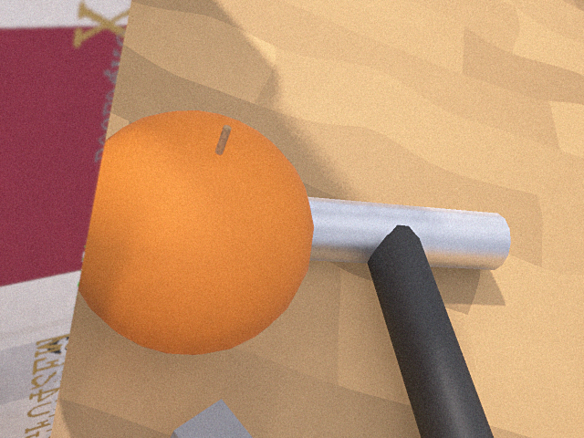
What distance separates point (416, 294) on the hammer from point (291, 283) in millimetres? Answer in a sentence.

Point (416, 294) on the hammer and point (291, 283) are 71mm apart.

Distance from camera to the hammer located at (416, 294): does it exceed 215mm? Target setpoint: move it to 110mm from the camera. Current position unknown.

yep

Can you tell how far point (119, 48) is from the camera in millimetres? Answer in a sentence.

Measured from the camera, point (119, 48) is 111mm away.

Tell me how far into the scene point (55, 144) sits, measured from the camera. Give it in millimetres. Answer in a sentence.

The distance between the lens and point (55, 144) is 120mm.

